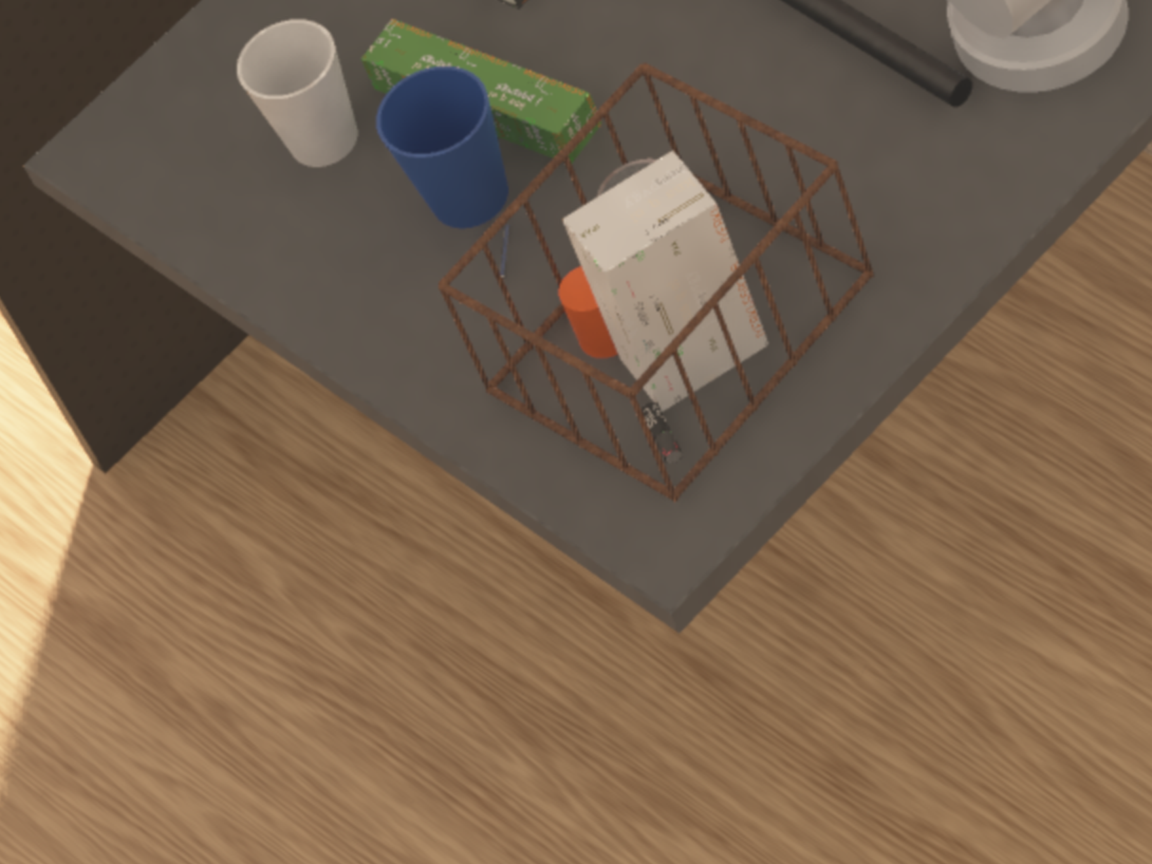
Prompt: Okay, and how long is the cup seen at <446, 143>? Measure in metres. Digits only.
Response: 0.12

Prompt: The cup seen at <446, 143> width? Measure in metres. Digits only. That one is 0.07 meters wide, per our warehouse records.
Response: 0.07

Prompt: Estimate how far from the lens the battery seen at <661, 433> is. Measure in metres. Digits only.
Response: 2.88

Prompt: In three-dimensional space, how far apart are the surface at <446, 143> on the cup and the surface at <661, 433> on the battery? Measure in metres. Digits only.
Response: 0.31

